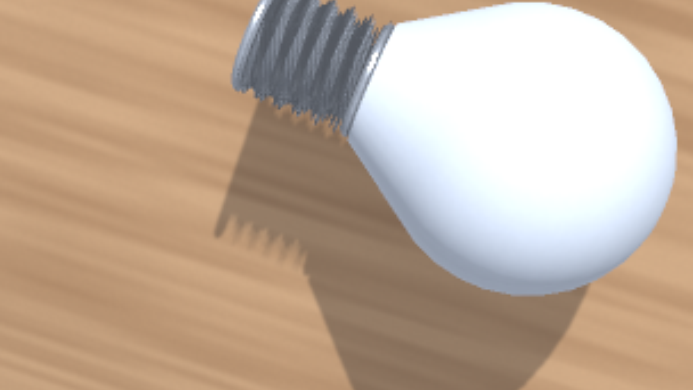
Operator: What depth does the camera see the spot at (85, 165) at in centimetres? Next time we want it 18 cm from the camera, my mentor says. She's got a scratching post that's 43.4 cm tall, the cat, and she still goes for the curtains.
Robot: About 14.6 cm
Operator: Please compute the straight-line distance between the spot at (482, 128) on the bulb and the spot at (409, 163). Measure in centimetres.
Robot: About 0.9 cm
